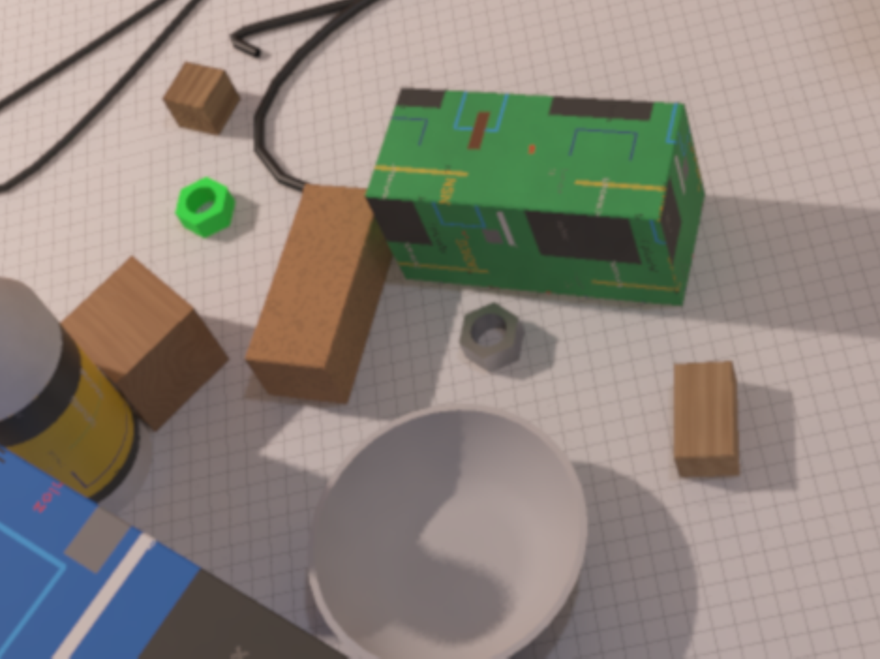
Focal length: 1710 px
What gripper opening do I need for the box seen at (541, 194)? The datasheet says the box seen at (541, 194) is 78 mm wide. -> 78 mm
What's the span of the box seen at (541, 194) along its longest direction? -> 130 mm
